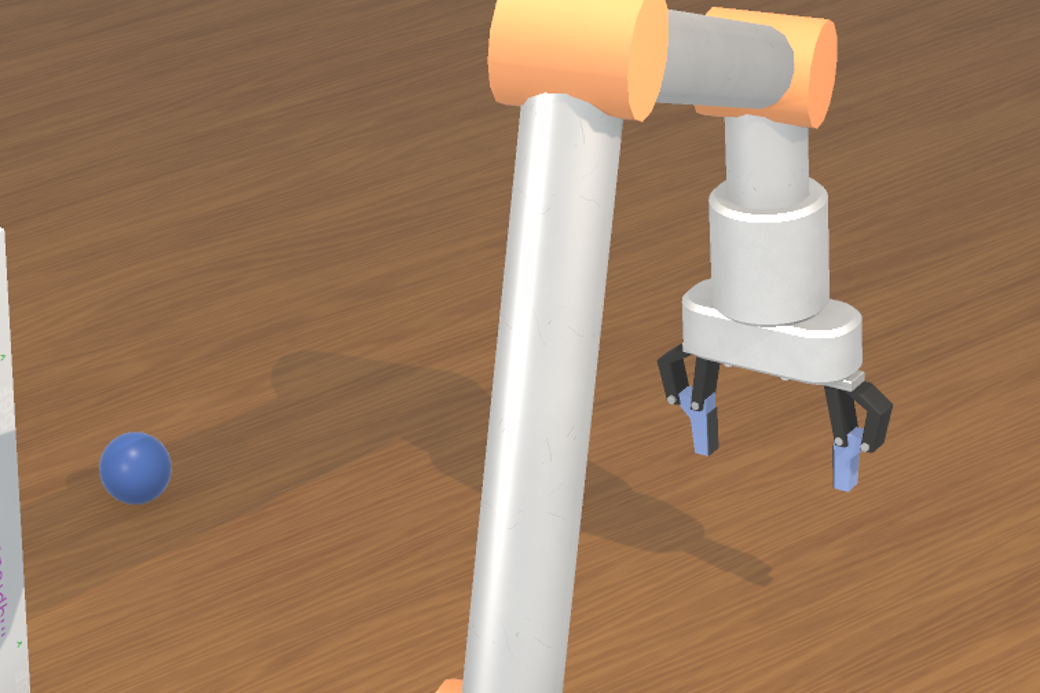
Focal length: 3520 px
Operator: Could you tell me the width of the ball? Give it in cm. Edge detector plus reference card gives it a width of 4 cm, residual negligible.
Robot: 4 cm
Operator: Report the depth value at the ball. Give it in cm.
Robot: 196 cm
